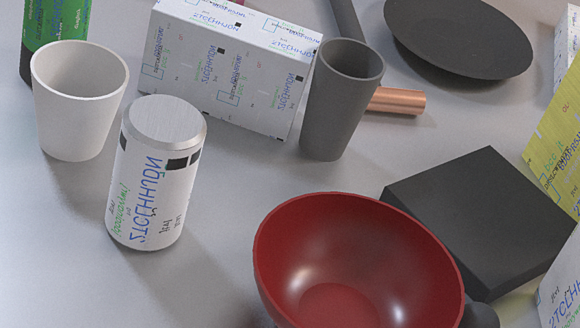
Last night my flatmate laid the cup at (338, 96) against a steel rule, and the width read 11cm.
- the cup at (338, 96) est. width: 11cm.
